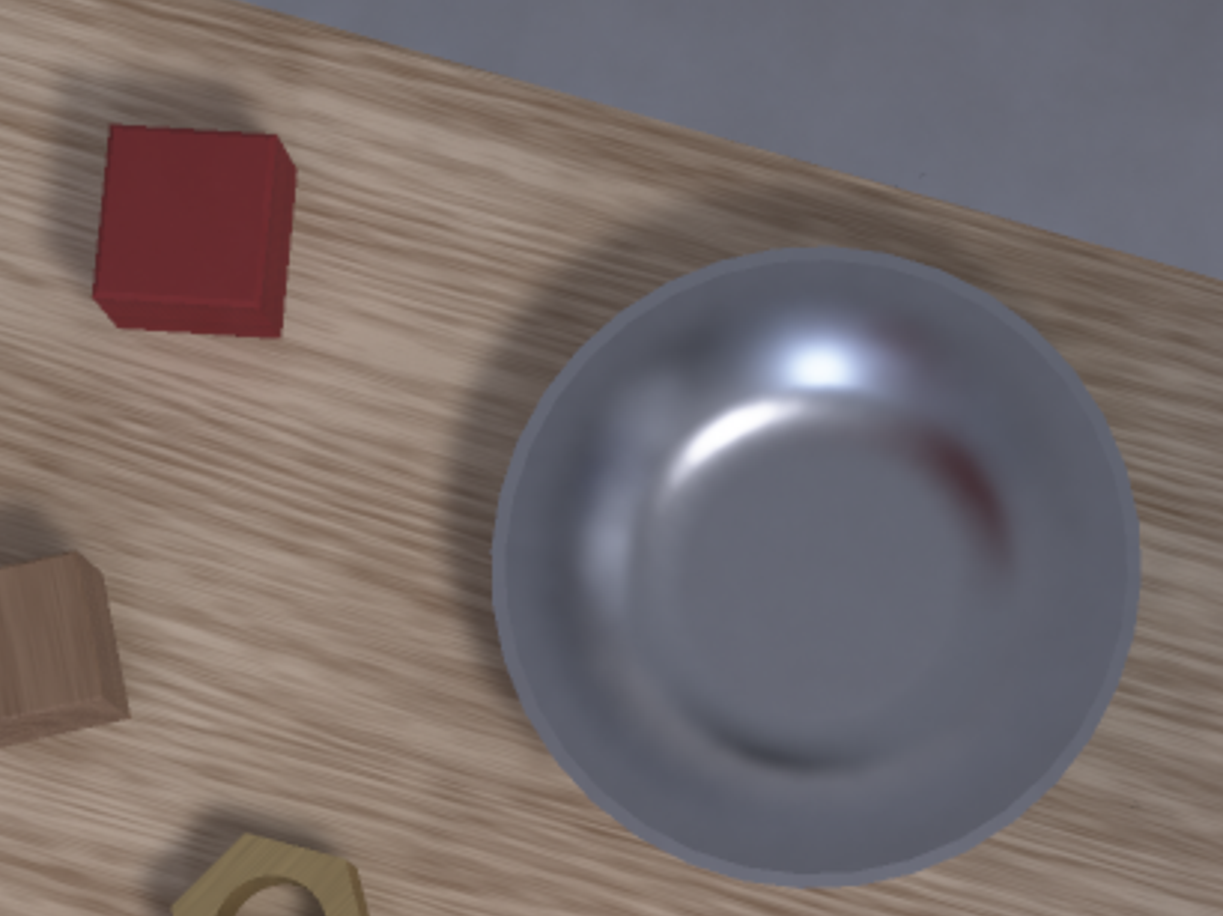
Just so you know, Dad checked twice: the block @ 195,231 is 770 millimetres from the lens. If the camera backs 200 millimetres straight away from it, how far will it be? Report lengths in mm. 970
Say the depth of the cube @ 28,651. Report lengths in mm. 759
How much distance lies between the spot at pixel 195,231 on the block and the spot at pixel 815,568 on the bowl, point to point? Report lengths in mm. 115
